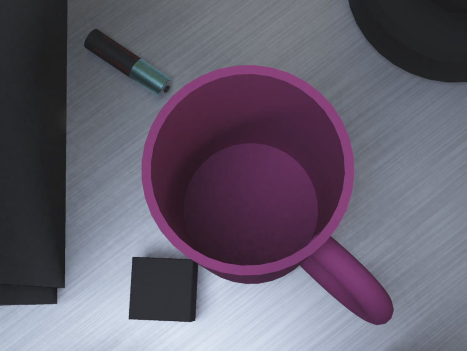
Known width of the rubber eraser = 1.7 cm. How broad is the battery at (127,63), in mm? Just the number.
10
